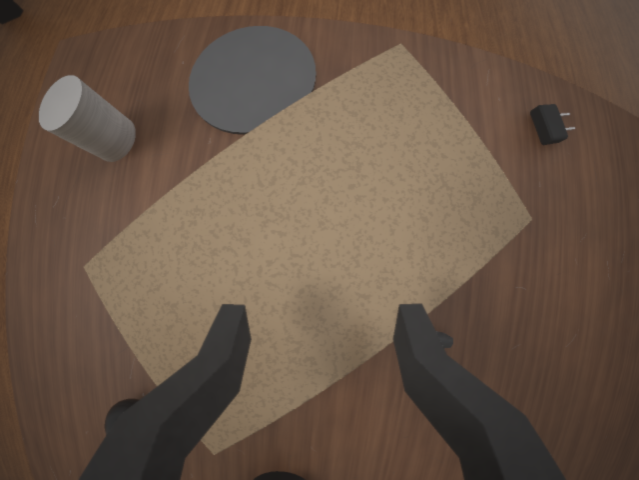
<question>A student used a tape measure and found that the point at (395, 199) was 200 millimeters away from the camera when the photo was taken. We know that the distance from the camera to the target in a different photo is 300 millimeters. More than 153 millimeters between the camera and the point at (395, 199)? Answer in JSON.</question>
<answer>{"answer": true}</answer>
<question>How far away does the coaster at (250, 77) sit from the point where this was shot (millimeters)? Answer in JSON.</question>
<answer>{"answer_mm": 235}</answer>
